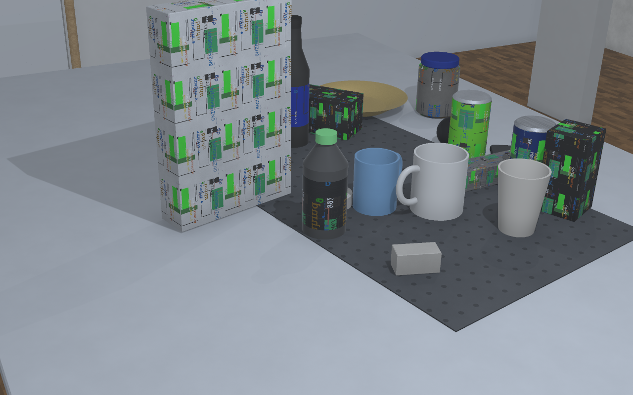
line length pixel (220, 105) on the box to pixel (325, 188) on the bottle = 188mm
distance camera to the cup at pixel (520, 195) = 1129mm
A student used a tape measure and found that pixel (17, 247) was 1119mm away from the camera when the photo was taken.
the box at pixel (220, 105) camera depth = 1129mm
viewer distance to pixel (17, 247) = 1119mm
